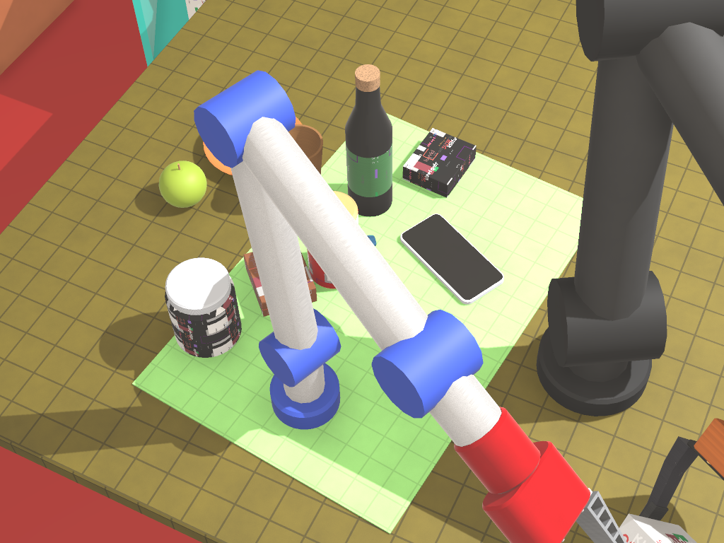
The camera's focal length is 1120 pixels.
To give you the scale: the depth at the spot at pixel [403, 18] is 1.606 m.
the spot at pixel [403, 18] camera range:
1.606 m
